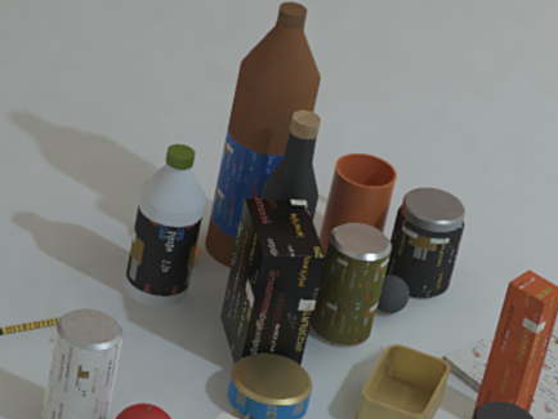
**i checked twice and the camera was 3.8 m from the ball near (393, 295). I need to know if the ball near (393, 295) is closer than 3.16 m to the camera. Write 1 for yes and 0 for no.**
0

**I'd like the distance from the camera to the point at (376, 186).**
3.92 m

